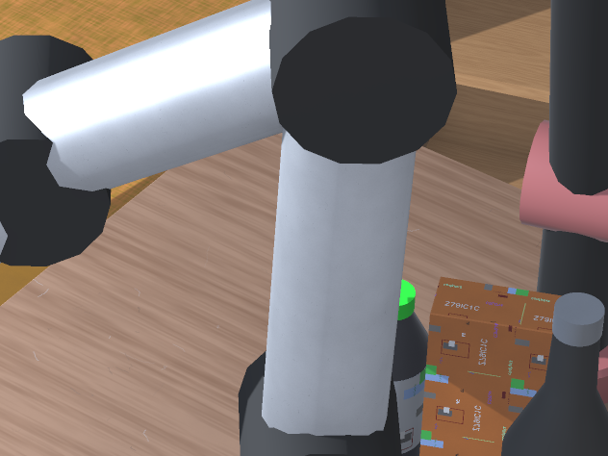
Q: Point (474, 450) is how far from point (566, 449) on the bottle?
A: 0.22 m
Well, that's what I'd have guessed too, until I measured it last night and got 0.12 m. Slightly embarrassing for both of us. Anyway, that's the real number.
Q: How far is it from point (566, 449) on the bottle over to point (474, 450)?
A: 0.12 m
